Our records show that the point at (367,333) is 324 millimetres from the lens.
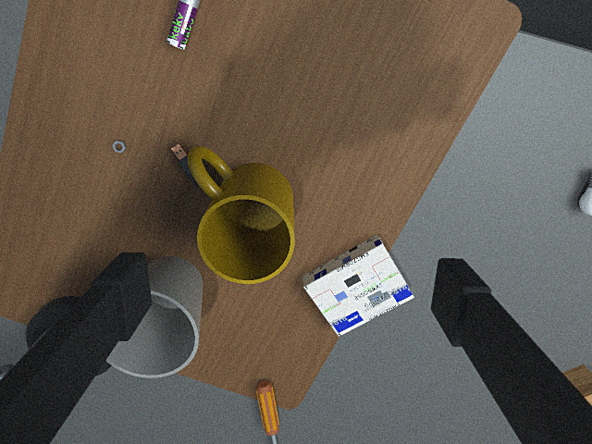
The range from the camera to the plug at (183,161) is 259 millimetres.
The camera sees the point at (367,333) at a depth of 324 millimetres.
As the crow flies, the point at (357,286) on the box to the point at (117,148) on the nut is 189 millimetres.
